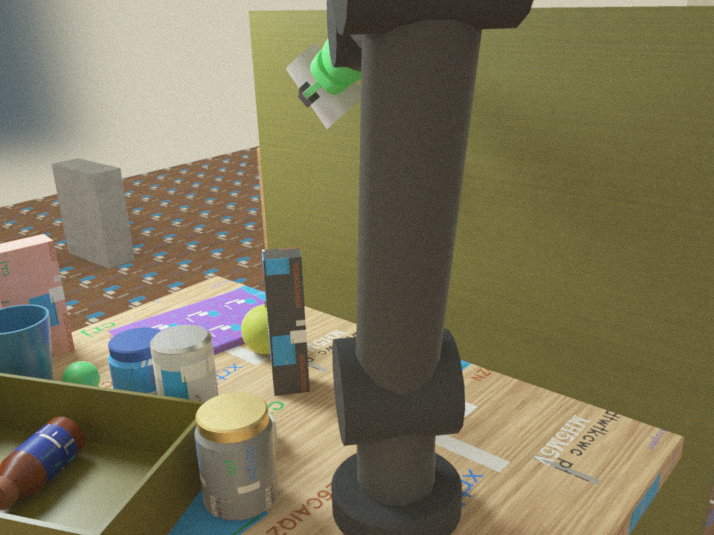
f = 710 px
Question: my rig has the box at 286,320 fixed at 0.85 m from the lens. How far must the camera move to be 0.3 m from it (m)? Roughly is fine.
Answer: 0.55

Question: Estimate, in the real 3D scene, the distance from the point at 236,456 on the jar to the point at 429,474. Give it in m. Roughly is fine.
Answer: 0.18

